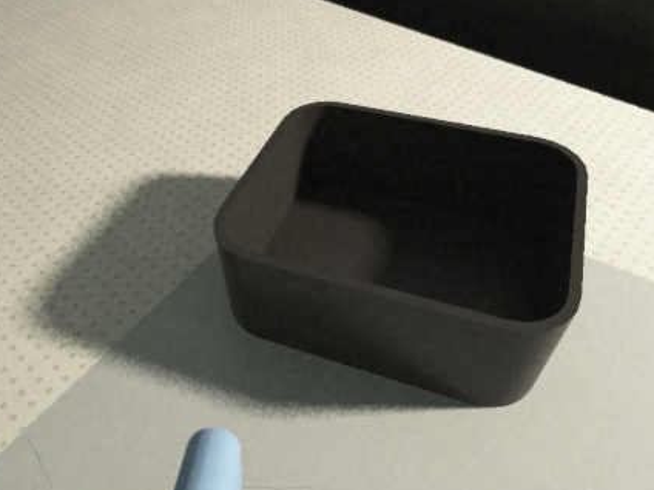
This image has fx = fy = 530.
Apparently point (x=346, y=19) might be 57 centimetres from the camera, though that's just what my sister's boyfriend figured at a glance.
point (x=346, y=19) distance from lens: 70.7 centimetres
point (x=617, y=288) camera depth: 39.3 centimetres
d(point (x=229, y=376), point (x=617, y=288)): 28.3 centimetres
